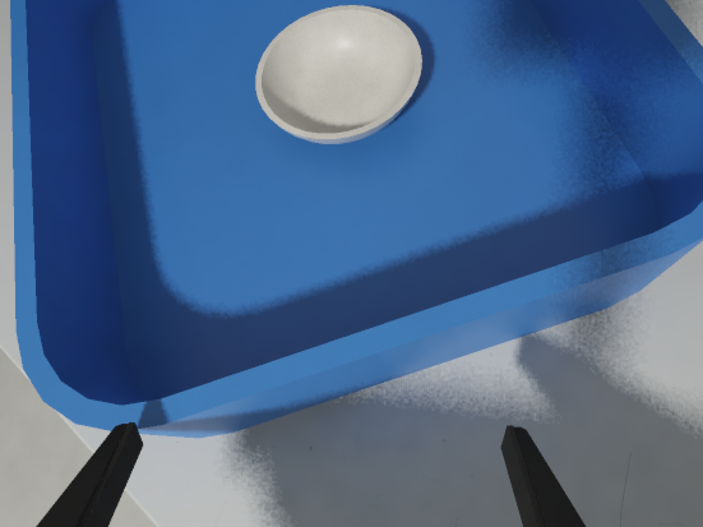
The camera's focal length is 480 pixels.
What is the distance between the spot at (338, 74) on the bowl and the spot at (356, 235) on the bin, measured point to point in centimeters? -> 9.1 cm.
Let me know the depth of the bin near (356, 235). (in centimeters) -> 21.9 cm.
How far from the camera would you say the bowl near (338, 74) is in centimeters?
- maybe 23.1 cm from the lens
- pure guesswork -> 25 cm.
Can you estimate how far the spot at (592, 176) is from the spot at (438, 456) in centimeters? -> 13.7 cm.
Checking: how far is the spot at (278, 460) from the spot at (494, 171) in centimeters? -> 15.6 cm.
